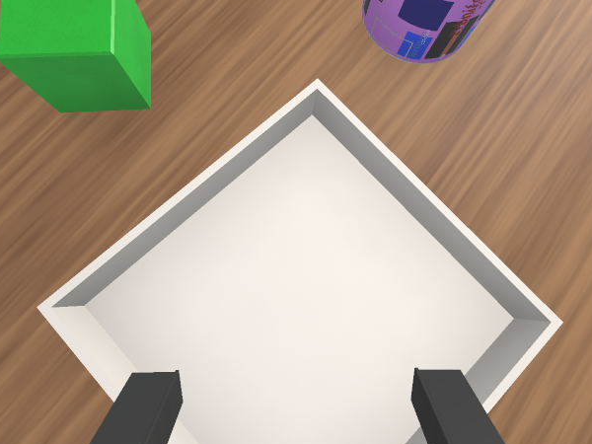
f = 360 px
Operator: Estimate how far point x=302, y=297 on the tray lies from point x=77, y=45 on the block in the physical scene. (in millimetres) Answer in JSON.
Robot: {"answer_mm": 148}
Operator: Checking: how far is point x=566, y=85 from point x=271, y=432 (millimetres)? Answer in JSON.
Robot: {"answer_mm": 256}
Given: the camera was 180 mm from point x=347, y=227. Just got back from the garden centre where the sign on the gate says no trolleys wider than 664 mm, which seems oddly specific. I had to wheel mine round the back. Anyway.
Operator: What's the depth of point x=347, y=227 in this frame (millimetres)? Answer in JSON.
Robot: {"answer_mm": 180}
